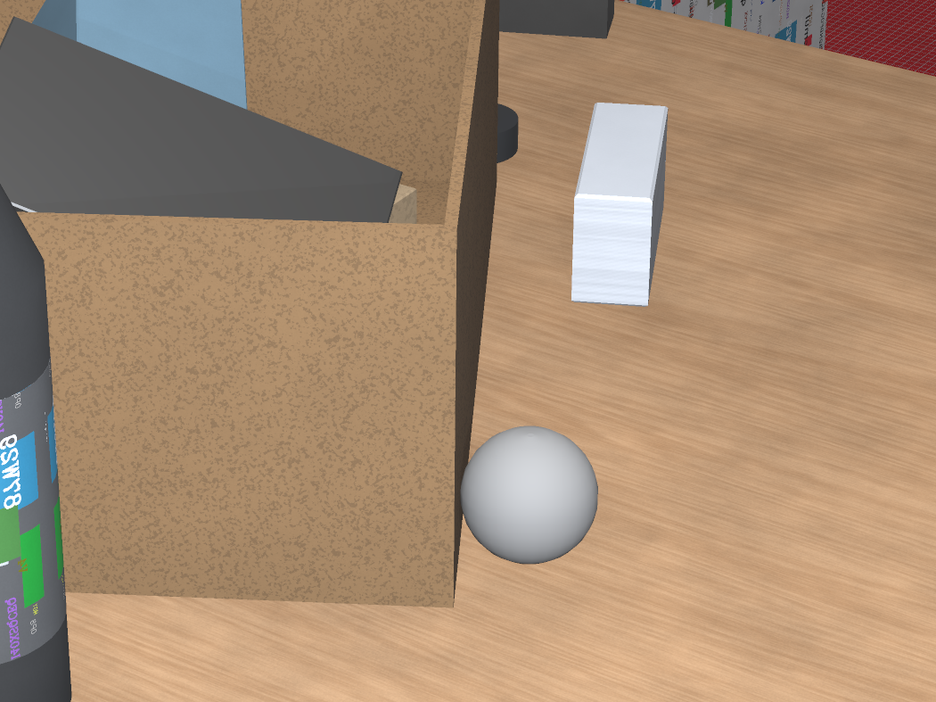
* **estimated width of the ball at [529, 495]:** 0.06 m
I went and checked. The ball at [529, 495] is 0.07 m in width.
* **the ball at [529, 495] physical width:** 0.07 m
